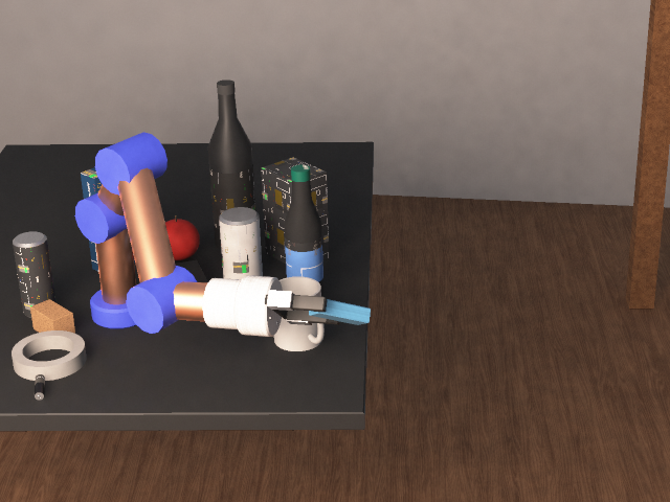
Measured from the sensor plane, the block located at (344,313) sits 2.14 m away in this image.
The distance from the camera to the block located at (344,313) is 2.14 m.
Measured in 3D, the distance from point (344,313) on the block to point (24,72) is 3.75 m.
